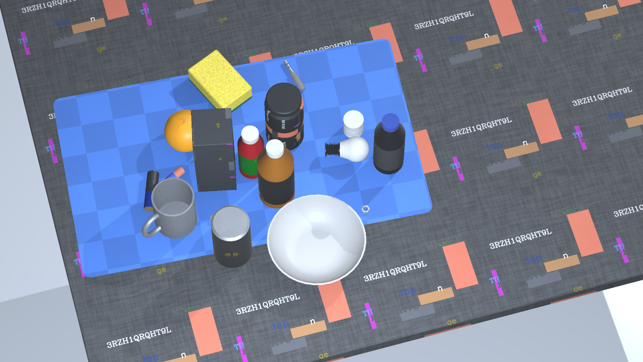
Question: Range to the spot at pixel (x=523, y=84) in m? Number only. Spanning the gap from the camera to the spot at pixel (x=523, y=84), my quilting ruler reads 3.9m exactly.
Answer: 3.9

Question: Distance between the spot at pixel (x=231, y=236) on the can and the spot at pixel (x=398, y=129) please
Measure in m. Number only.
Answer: 0.34

